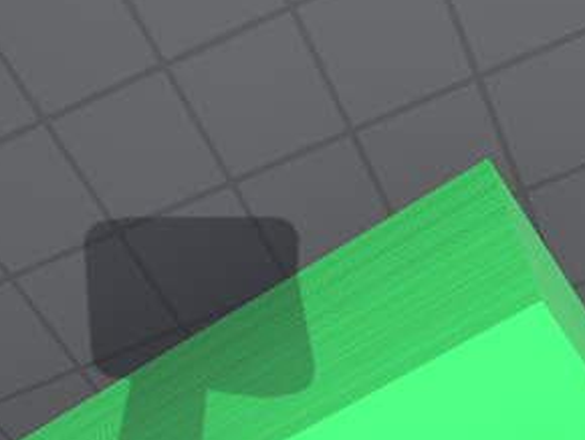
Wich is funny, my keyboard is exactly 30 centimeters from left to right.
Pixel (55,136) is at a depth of 17.6 centimeters.
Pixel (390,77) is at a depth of 16.7 centimeters.
